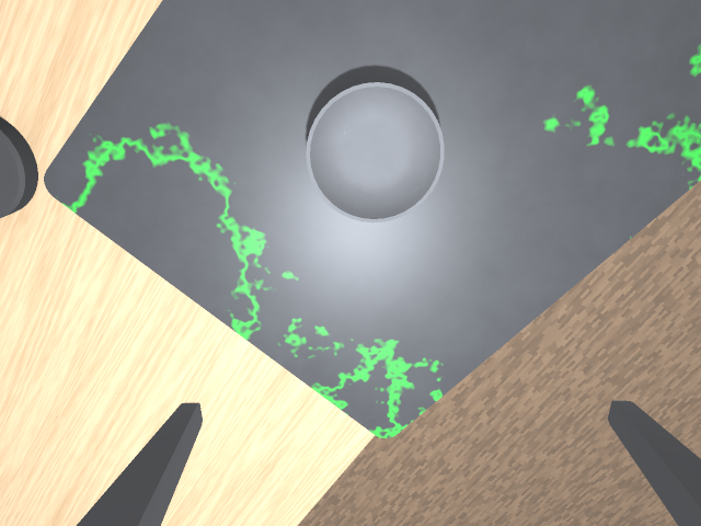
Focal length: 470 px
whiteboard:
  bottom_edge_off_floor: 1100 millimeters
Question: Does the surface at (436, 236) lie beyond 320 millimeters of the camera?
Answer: yes

